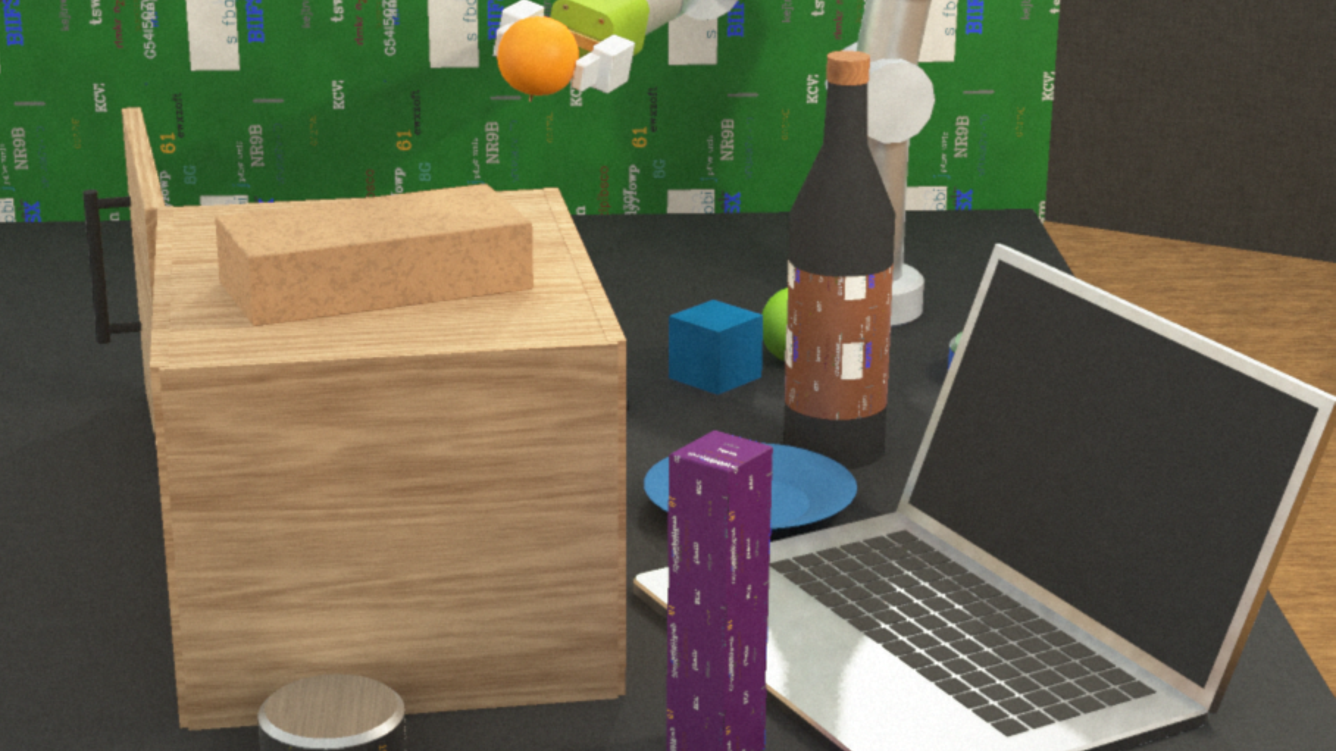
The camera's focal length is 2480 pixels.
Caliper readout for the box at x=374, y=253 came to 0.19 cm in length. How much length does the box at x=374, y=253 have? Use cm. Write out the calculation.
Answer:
0.19 cm can't be right, so I'll go by the picture.
Depth ≈ 149.0 cm
Edge pixels: (220, 272), (531, 235)
Apparent span = √((531 - 220)² + (272 - 235)²) = 313 px
Actual span = depth · apparent span / focal length = 149.0 · 313 / 2480 = 18.8 cm
